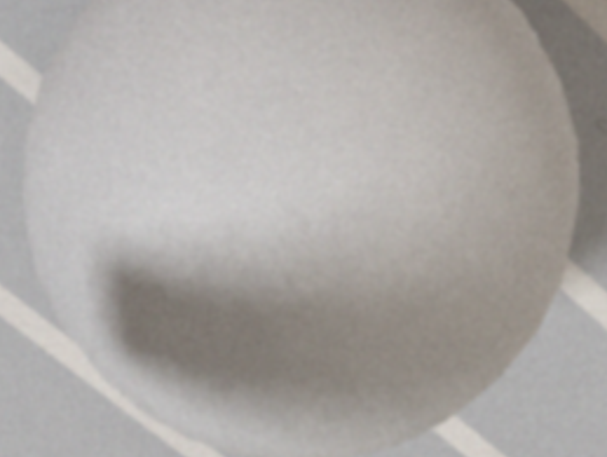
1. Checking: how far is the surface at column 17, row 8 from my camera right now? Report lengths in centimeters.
19
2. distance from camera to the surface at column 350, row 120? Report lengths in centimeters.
13
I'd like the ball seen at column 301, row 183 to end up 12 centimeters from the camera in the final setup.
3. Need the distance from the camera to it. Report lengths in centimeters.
13
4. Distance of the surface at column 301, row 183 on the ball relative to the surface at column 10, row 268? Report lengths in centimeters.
9
